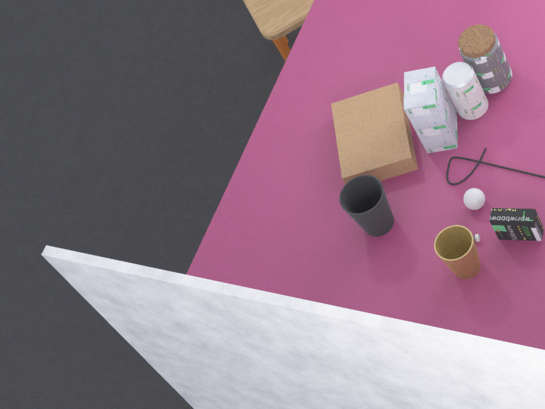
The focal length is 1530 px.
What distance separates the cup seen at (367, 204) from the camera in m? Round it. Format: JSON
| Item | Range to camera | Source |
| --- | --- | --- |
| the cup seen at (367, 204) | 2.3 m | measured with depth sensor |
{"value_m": 2.3}

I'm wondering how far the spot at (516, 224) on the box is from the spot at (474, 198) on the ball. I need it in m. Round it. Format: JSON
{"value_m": 0.1}

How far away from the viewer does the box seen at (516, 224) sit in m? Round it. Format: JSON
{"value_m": 2.2}

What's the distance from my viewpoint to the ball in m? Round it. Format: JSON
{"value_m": 2.2}

